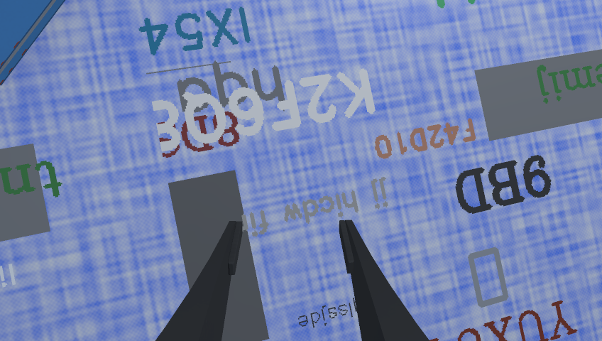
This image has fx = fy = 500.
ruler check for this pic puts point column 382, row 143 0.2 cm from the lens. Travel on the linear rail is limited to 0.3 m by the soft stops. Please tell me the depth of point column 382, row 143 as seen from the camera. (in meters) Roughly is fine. 0.2 cm can't be right. It looks like about 0.2 m.
